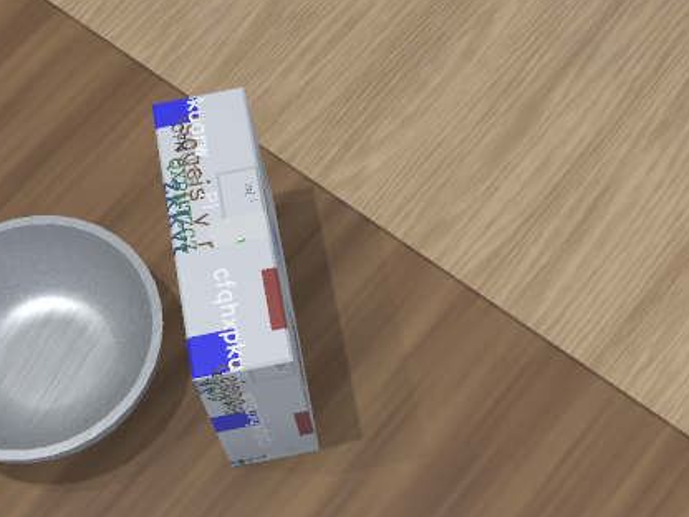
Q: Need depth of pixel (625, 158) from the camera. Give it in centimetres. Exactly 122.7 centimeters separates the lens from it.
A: 122.7 cm.
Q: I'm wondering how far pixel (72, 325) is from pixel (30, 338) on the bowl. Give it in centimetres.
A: Around 1.4 cm.
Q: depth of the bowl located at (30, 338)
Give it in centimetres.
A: Around 48.7 cm.
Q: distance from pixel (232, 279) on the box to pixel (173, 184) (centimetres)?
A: Around 3.5 cm.
